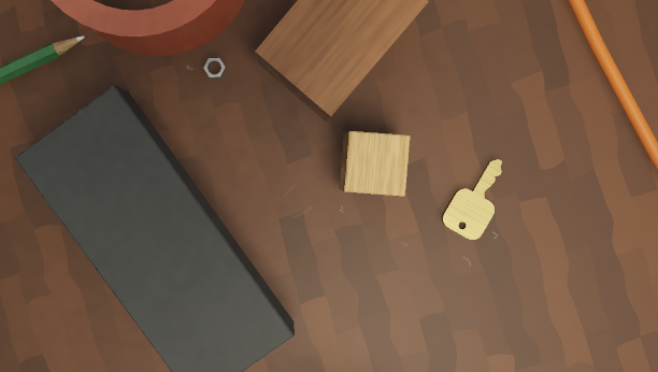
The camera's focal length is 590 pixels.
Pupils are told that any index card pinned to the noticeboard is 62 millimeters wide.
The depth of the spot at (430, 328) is 313 millimeters.
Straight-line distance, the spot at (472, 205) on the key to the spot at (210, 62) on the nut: 153 millimeters.
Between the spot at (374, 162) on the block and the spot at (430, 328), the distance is 98 millimeters.
